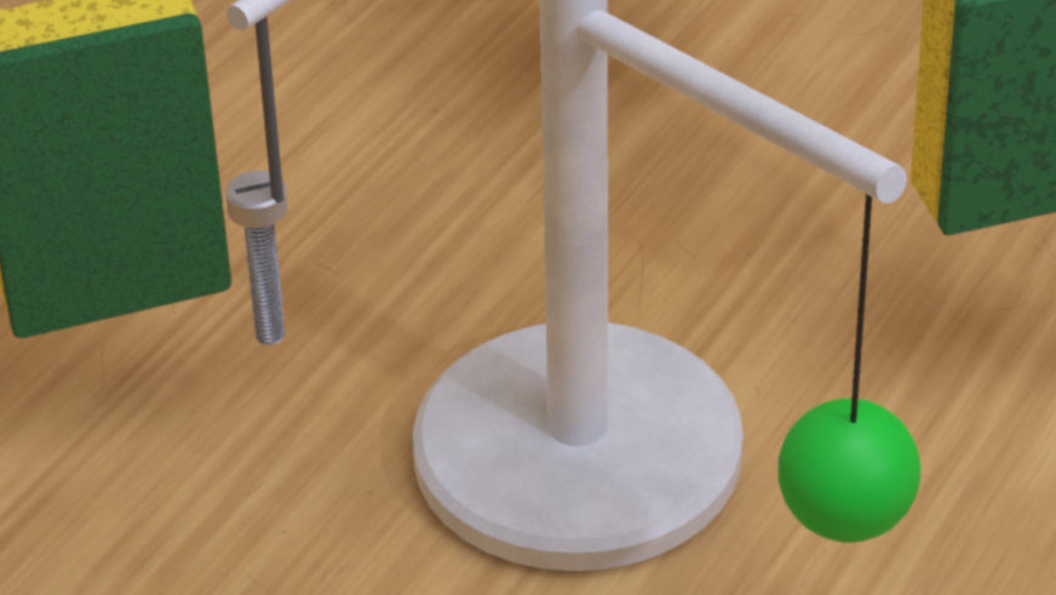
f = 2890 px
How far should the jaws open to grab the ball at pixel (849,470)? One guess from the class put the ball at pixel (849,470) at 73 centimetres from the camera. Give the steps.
Distance ≈ 79.2 cm
Endpoints: (781, 492), (917, 447)
Size in the image = sqrt((917 - 781)^2 + (492 - 447)^2) = 143 px
Real size = distance * size in the image / focal length = 79.2 * 143 / 2890 = 3.9 cm
